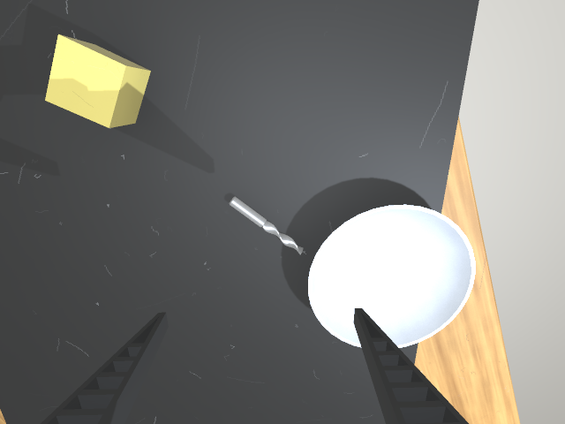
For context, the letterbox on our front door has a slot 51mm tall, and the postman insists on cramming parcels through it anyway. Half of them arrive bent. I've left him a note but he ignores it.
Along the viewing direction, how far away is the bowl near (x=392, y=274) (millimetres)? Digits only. 266
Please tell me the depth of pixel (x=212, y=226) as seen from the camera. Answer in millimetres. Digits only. 253
